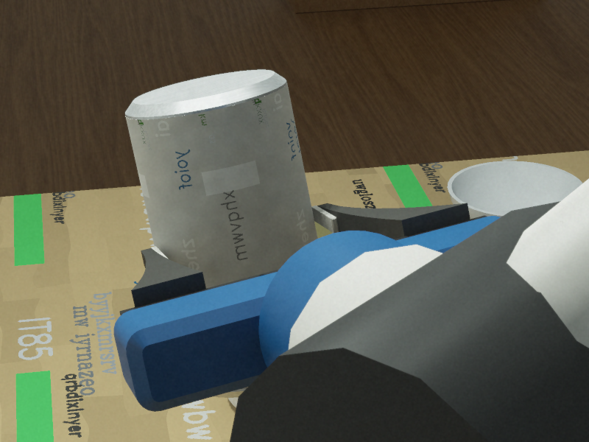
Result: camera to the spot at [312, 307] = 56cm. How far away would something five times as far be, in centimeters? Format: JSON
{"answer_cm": 280}
